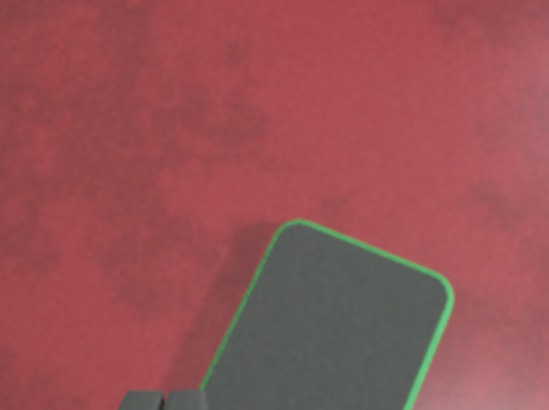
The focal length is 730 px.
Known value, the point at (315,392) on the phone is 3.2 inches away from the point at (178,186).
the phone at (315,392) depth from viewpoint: 8 inches
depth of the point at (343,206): 9 inches
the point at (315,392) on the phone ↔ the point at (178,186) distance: 3.2 inches
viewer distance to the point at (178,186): 9.5 inches
